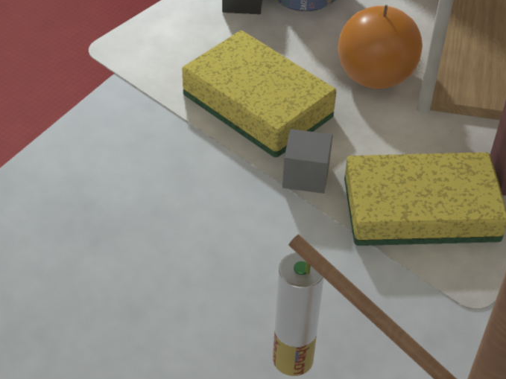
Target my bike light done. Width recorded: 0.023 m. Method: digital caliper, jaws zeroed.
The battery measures 0.017 m across.
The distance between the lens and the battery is 0.395 m.
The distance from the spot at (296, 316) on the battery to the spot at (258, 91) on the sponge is 0.433 m.
